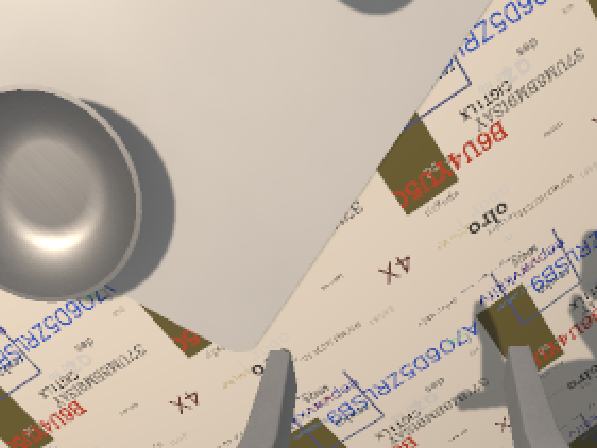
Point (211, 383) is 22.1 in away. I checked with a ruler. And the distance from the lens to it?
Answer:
22.1 in.
